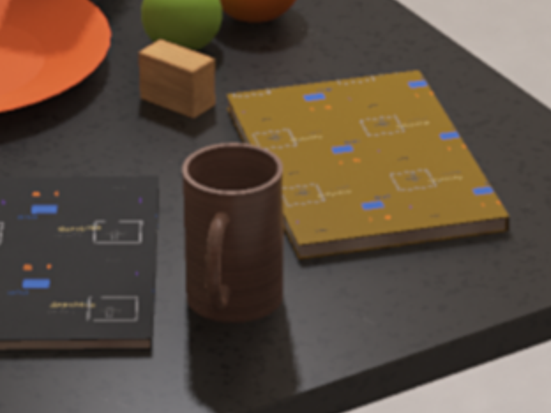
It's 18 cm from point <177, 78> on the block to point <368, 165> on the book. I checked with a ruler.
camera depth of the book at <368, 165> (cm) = 205
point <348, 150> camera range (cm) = 207
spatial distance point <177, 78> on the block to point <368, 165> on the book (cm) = 18
